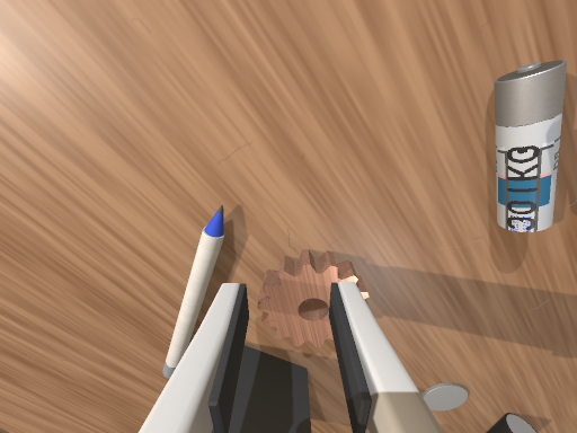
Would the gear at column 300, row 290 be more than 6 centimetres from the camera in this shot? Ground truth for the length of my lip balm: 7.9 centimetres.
yes
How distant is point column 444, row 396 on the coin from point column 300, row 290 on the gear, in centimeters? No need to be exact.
12 centimetres
